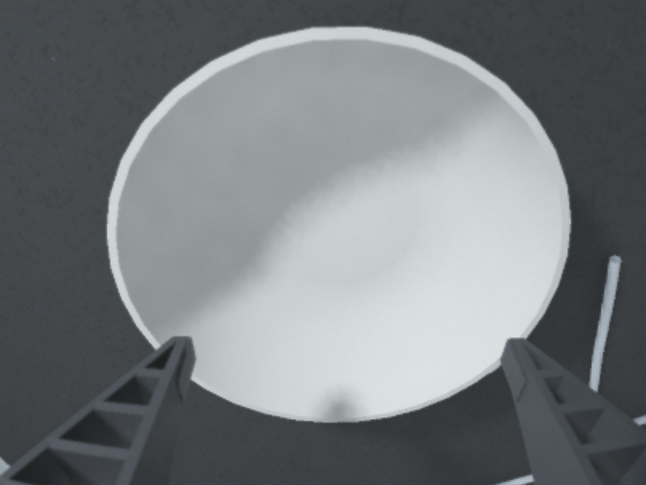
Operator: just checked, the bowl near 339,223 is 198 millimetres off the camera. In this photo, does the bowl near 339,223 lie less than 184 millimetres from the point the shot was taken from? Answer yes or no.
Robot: No.
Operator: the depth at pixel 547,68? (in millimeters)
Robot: 165 millimetres.
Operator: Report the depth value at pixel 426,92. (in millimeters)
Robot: 152 millimetres.
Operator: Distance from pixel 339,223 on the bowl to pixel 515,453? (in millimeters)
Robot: 241 millimetres.
